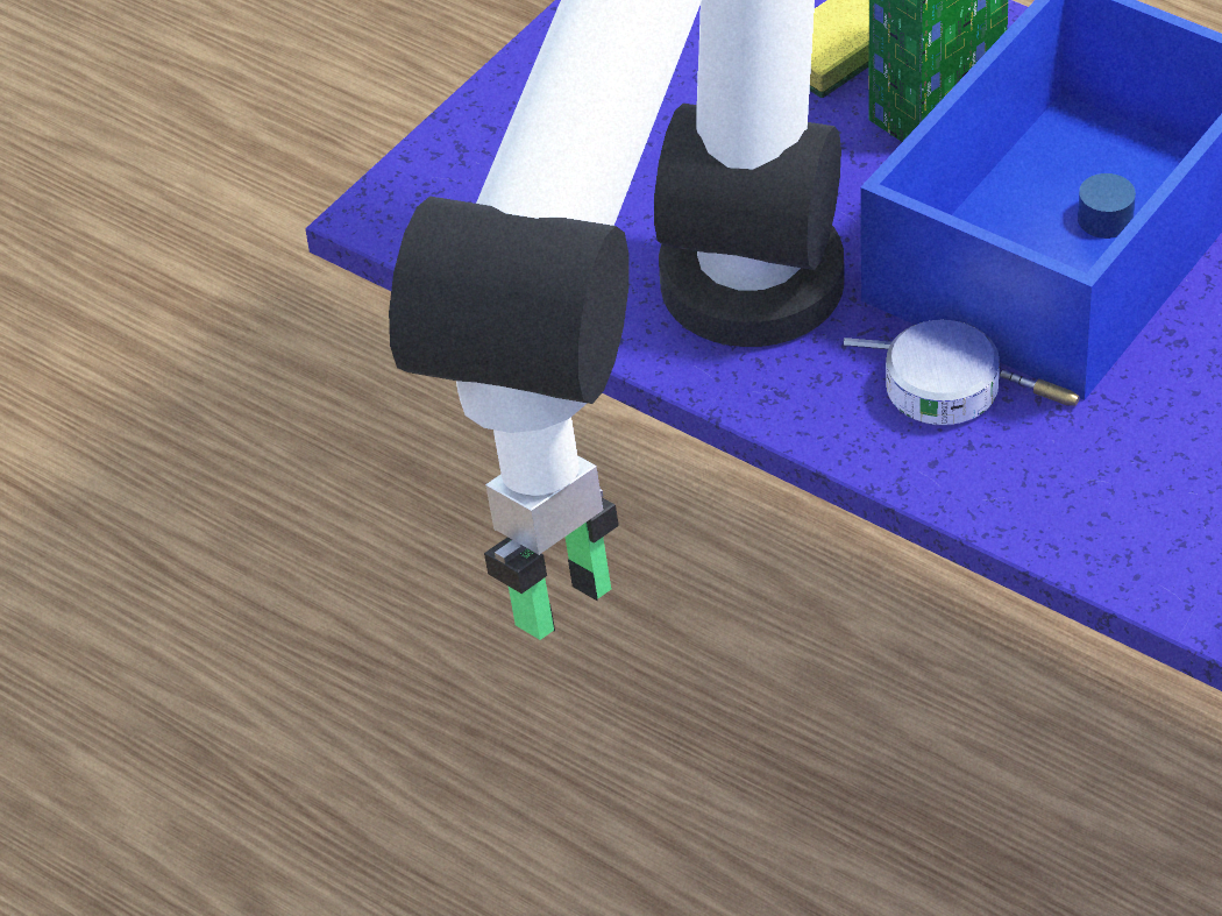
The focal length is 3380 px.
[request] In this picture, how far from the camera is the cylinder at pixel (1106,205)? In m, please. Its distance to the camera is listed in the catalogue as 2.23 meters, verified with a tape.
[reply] Depth: 2.23 meters.
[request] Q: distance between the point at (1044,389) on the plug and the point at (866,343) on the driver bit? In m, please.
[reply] I get 0.12 meters.
